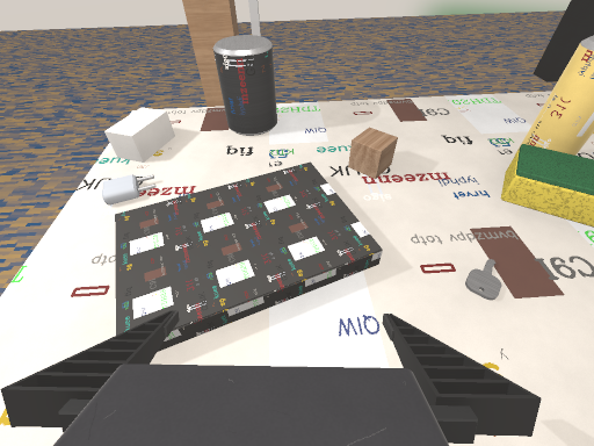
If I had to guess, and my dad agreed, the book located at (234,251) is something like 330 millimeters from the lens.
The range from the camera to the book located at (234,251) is 253 millimeters.
